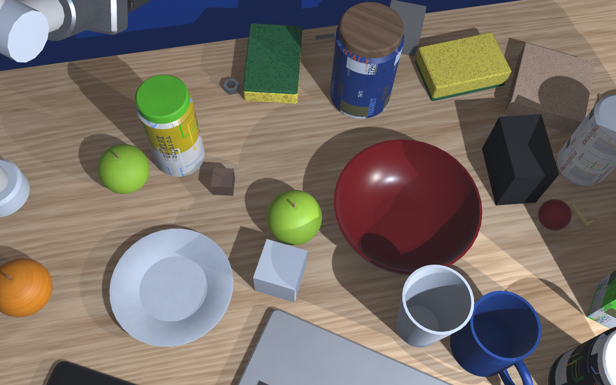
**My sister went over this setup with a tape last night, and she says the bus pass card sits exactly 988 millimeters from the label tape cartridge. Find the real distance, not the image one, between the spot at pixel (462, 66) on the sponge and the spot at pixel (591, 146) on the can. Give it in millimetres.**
207 millimeters.

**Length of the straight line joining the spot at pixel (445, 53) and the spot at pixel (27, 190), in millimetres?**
586 millimeters.

